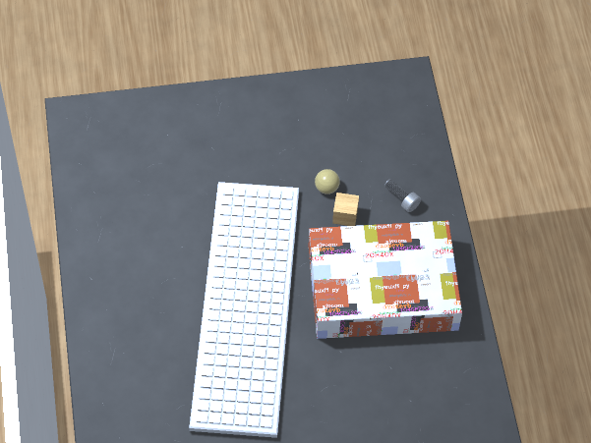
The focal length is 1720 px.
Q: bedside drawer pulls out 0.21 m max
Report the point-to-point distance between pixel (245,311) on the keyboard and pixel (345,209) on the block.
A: It comes to 0.23 m.
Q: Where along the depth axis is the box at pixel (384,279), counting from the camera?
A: 2.61 m from the camera.
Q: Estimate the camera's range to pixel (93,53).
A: Roughly 3.75 m from the viewpoint.
